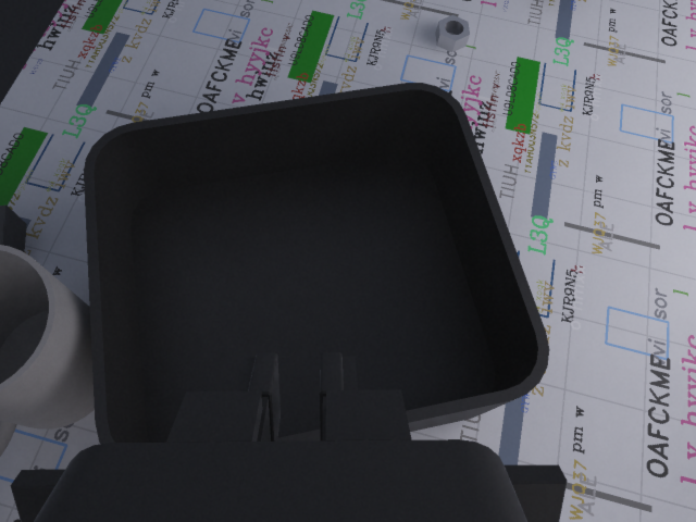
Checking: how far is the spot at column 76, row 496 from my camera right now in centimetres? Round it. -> 10 centimetres
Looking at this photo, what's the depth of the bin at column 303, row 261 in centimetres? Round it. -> 40 centimetres
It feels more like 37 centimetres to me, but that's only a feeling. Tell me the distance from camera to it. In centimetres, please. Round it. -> 40 centimetres
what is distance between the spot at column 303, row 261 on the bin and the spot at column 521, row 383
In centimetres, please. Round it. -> 17 centimetres
